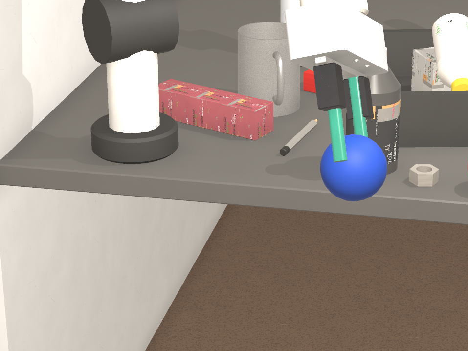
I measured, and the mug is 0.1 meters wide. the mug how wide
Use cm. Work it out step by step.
True size ≈ 10.0 cm (given)
No estimate is needed, so the answer is 10.0 cm.
